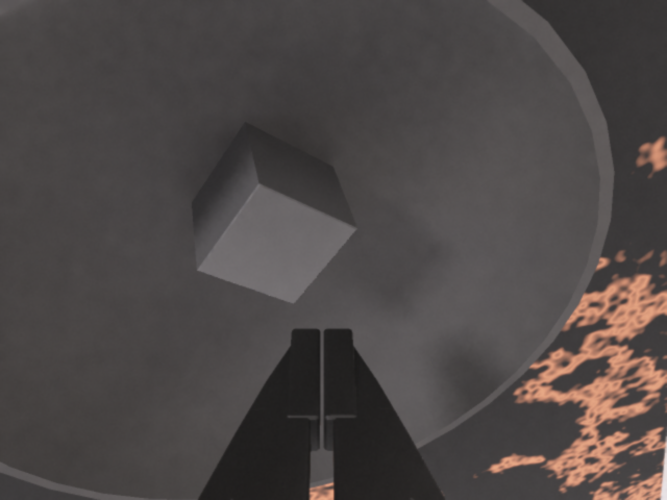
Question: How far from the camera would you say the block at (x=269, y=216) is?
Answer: Roughly 128 millimetres

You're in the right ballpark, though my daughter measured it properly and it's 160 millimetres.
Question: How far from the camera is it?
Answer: 160 millimetres

